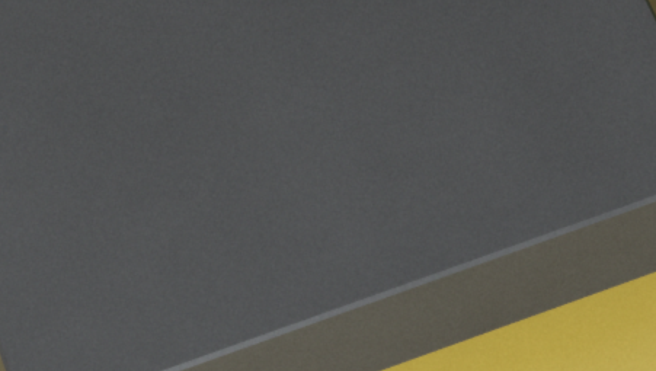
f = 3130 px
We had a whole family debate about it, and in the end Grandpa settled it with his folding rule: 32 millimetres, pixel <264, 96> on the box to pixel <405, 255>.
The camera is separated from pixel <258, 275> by 439 millimetres.
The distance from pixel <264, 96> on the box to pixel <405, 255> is 32 millimetres.
